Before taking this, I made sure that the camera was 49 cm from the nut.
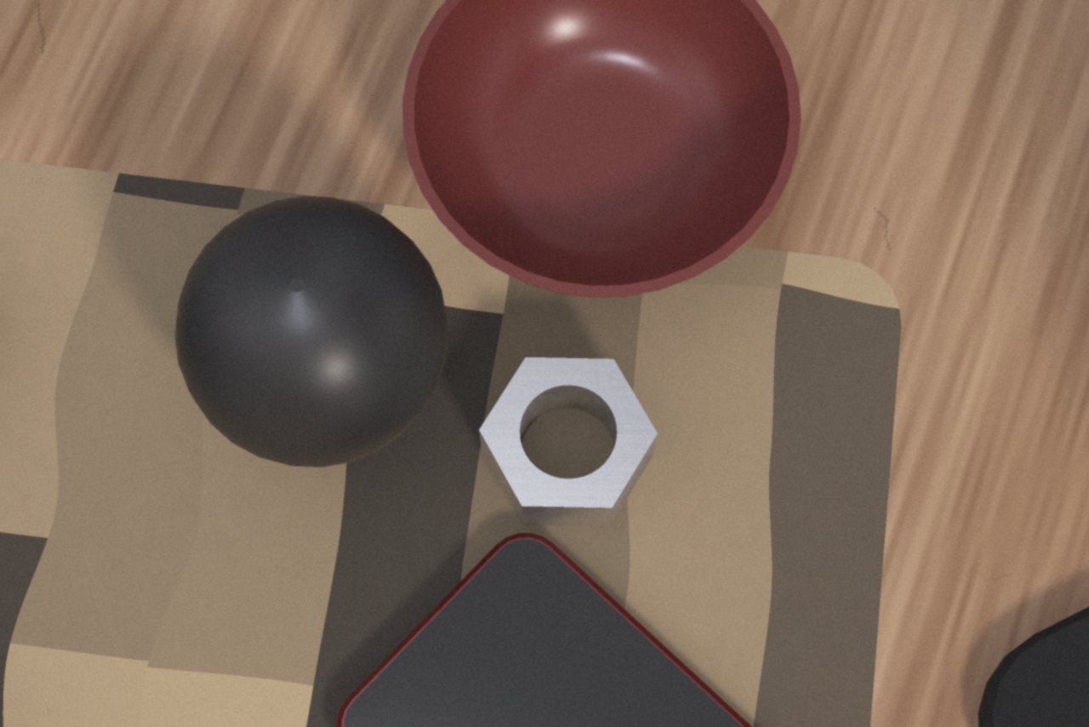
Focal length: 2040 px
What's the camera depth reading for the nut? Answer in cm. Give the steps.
Depth = 49.0 cm (as stated)
So the depth is 49.0 cm.
